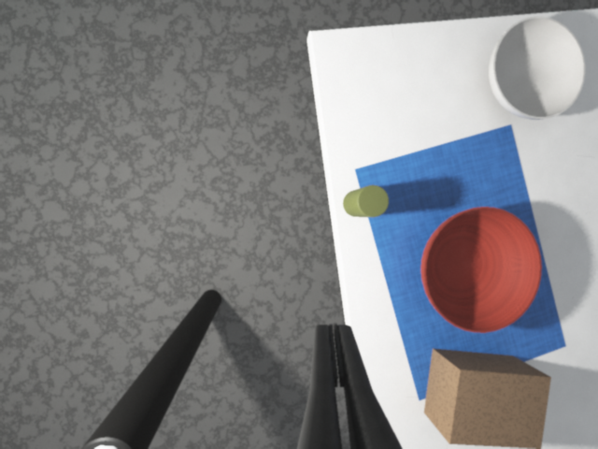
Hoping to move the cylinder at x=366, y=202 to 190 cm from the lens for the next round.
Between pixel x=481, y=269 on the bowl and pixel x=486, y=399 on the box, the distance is 20.1 cm.
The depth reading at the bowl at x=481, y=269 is 54 cm.
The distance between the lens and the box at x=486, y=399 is 46.8 cm.
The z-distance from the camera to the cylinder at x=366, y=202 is 43.2 cm.
